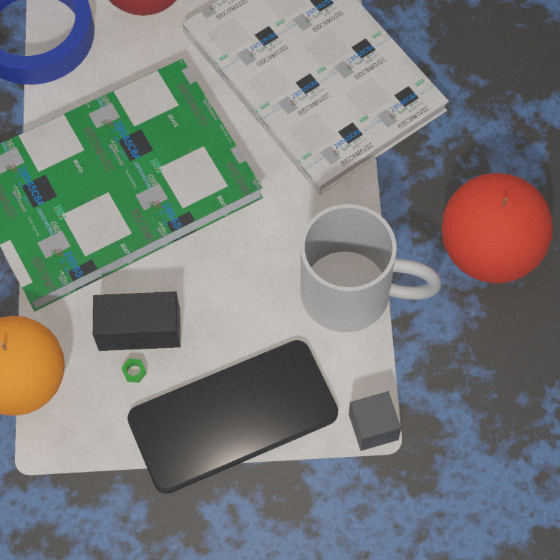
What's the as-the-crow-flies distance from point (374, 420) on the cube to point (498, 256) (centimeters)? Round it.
15 centimetres
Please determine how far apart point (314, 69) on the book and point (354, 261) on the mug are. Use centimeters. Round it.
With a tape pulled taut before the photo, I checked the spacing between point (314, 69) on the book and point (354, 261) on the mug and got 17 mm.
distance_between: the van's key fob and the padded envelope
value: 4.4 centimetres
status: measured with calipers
I think there's been a mix-up: it looks like 17 centimetres, not 17 mm.
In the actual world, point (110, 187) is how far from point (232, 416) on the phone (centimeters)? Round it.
21 centimetres
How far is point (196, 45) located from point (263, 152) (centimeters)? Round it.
12 centimetres
